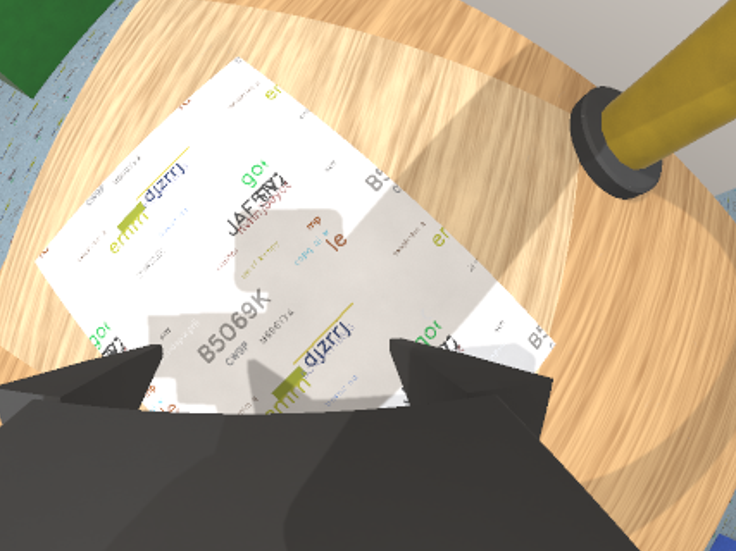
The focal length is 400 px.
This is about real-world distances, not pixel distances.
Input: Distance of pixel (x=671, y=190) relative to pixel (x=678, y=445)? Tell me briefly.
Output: Close to 216 mm.
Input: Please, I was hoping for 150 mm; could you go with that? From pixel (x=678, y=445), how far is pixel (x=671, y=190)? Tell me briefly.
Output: Roughly 216 mm in a straight line.
